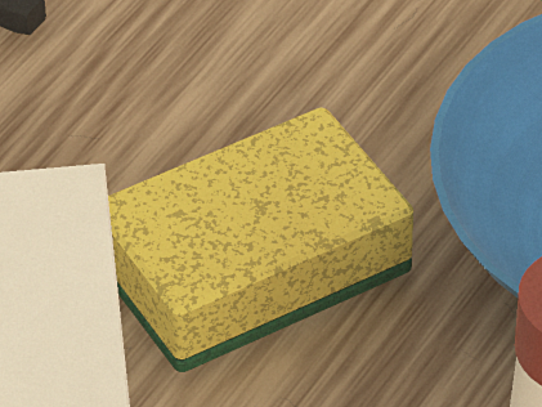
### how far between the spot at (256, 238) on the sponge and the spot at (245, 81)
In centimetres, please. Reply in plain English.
A straight line from the spot at (256, 238) on the sponge to the spot at (245, 81) would be 12 cm long.

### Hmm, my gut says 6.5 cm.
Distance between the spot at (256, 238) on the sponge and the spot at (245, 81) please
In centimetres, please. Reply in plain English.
Between the spot at (256, 238) on the sponge and the spot at (245, 81), the distance is 12 cm.

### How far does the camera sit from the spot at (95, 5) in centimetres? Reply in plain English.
The spot at (95, 5) has a depth from the camera of 116.2 cm.

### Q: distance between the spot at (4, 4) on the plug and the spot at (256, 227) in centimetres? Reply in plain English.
As the crow flies, the spot at (4, 4) on the plug to the spot at (256, 227) is 17.3 cm.

